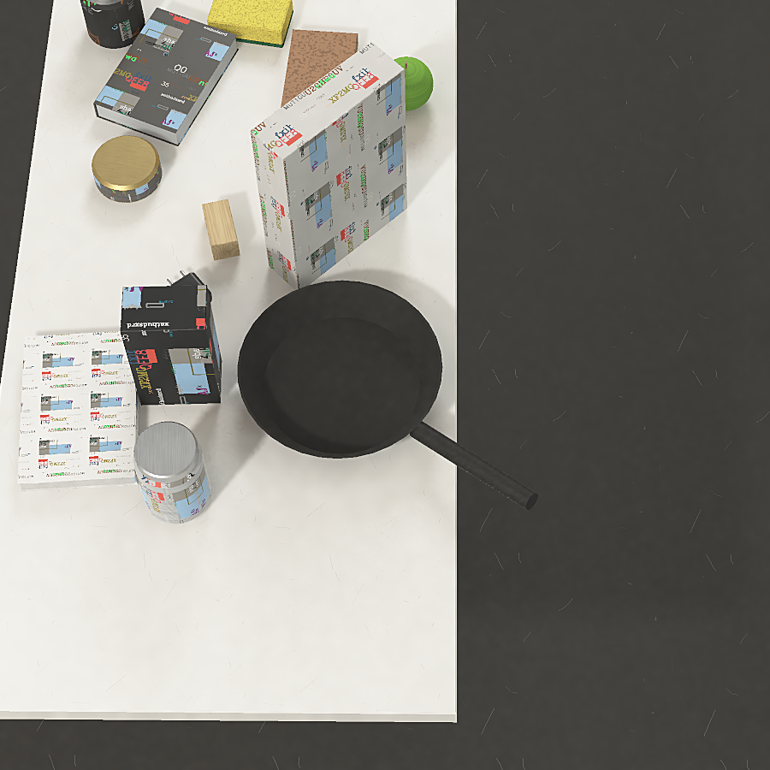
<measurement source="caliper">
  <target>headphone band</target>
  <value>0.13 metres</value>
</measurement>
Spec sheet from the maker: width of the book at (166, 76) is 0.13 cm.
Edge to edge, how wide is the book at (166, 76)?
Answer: I think there's been a mix-up: it looks like 0.13 metres, not 0.13 cm.
